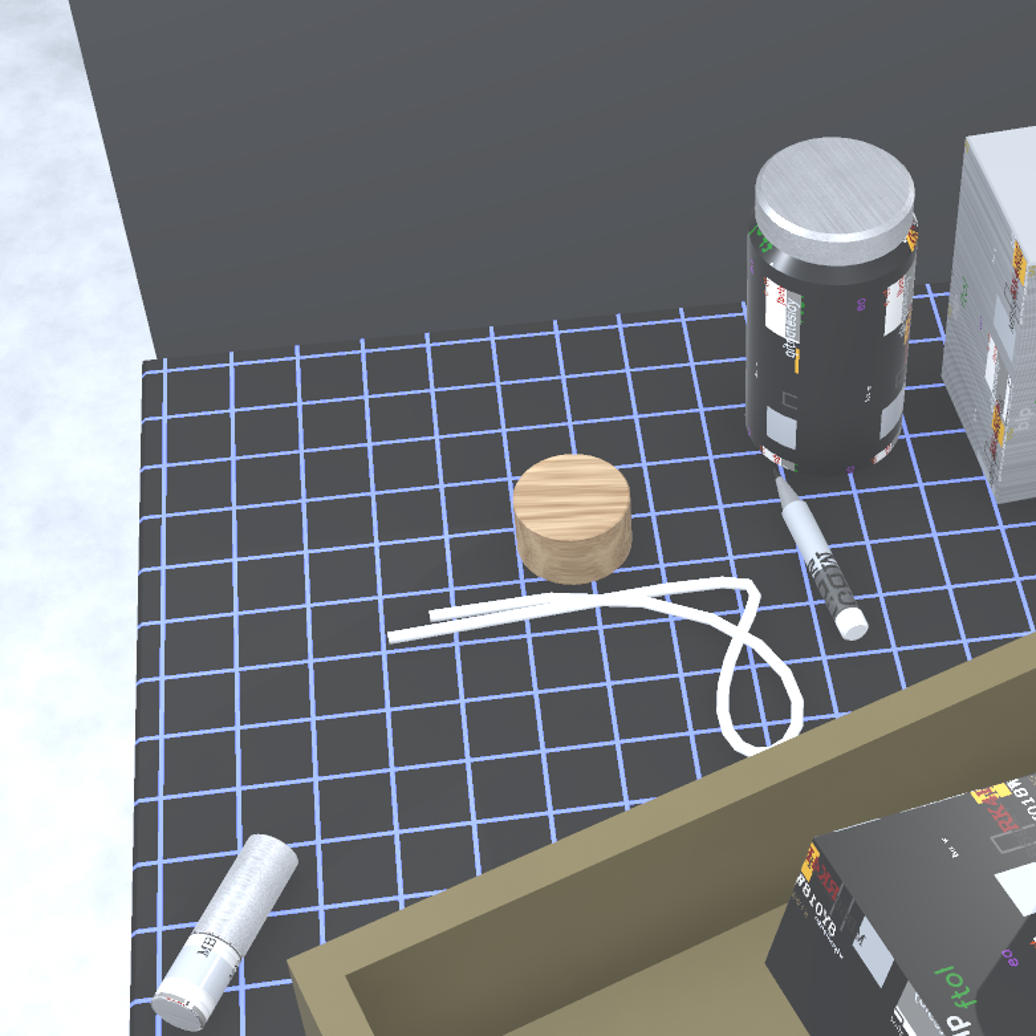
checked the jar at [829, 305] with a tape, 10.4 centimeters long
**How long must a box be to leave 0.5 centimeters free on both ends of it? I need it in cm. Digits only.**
11.4

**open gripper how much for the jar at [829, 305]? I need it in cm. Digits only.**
4.7

